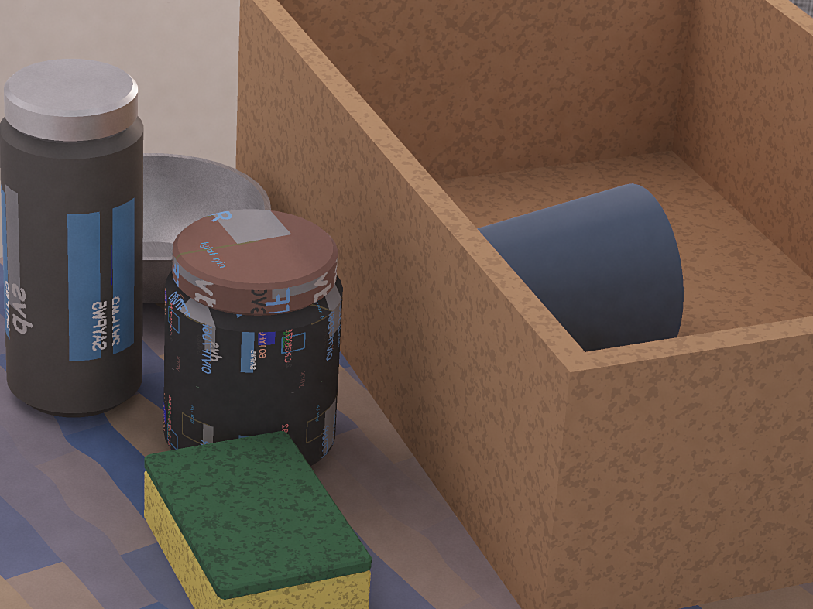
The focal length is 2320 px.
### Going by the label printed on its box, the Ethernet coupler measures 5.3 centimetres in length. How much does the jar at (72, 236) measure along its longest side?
16 centimetres

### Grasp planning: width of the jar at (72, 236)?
6 centimetres

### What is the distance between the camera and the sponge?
90 centimetres

